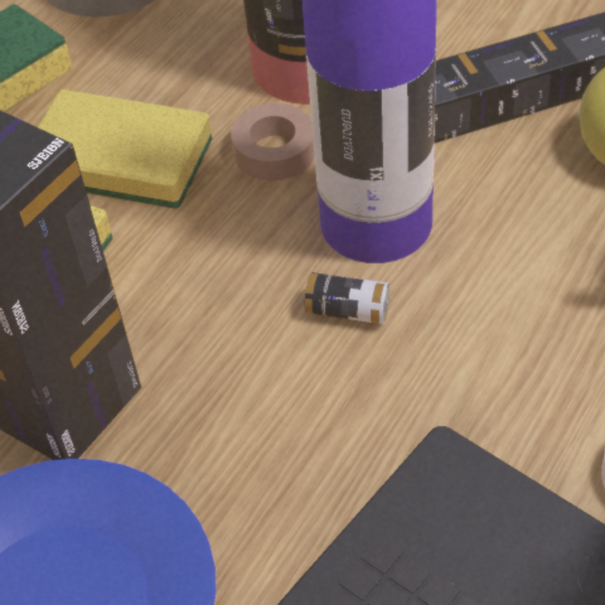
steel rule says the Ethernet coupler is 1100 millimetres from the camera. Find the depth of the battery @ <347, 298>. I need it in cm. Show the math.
Real size: about 5.3 cm
Edge pixels: (305, 292), (389, 304)
Size in the image = sqrt((389 - 305)^2 + (304 - 292)^2) = 85 px
Focal length: about 1290 px
Distance from the camera = focal length * real size / size in the image = 1290 * 5.3 / 85 = 80.4 cm
